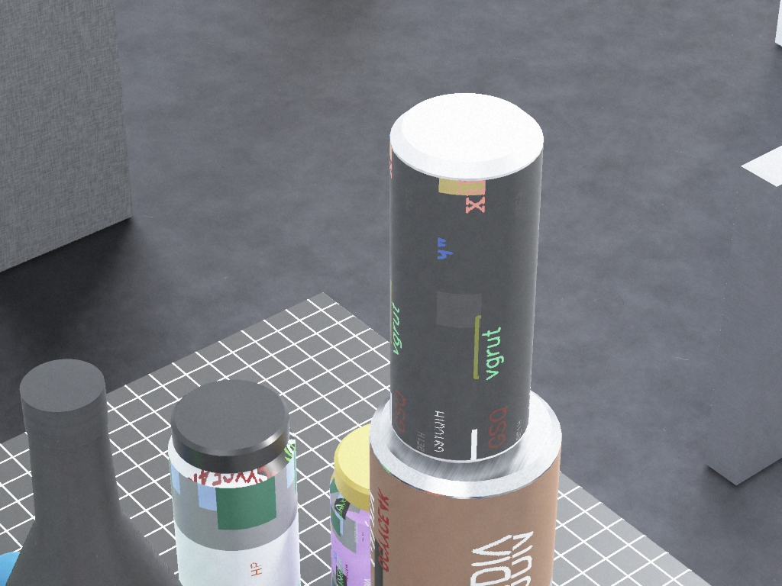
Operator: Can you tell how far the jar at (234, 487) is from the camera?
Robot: 962 millimeters from the camera.
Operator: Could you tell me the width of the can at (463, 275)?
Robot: Just about 52 millimeters.
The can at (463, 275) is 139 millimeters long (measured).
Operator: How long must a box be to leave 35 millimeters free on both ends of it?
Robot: That comes to 209 millimeters.
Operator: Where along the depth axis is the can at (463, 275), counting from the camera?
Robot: That's 700 millimeters.
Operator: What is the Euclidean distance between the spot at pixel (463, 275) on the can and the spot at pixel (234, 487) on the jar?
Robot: 297 millimeters
